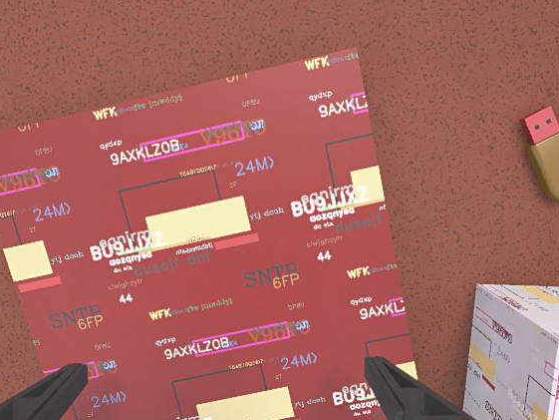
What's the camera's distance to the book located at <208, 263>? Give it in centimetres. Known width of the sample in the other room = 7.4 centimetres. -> 18.8 centimetres
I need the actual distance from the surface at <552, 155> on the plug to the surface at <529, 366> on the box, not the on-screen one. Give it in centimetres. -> 8.9 centimetres
